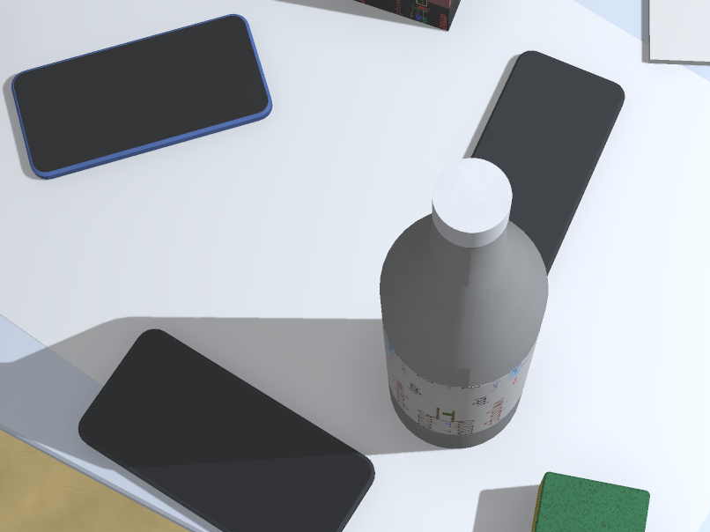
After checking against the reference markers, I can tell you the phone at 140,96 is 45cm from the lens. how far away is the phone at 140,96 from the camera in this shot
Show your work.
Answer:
Distance ≈ 45.0 cm (given)
There's nothing to calculate: the depth is 45.0 cm.
